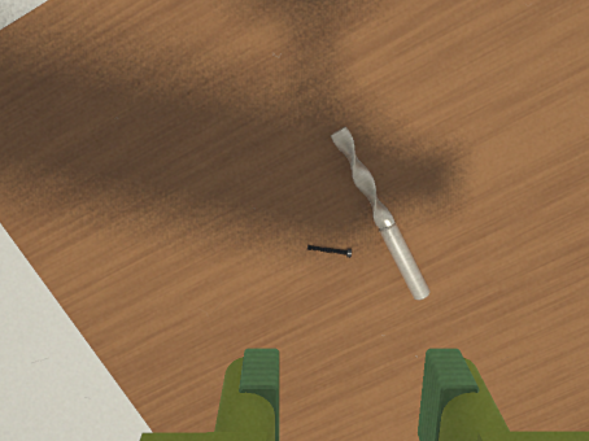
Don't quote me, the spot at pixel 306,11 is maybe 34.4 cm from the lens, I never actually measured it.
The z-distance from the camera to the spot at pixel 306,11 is 33 cm.
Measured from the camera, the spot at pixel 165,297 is 38.6 cm away.
